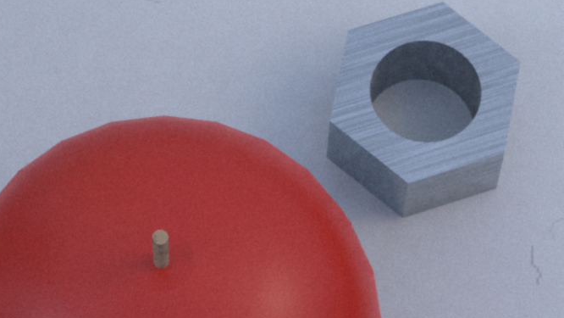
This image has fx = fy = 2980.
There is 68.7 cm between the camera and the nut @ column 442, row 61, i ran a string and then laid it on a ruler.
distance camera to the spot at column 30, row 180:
61.1 cm
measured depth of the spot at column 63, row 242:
59.3 cm
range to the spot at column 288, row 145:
69.1 cm
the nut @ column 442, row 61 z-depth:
68.7 cm
